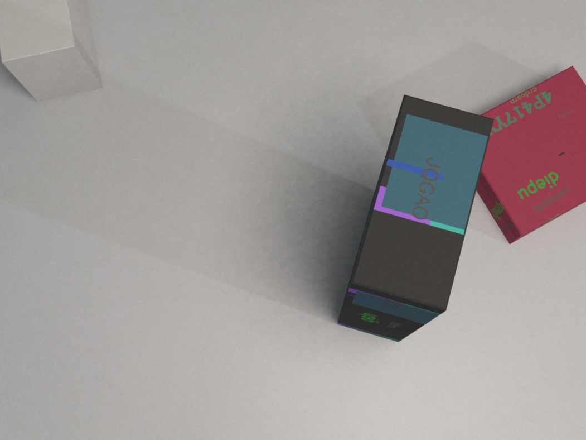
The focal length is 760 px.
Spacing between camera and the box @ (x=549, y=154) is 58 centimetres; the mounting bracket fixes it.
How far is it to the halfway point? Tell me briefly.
Going by the figure you gave, it's 29 centimetres.
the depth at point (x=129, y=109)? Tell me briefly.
Depth: 63.5 centimetres.
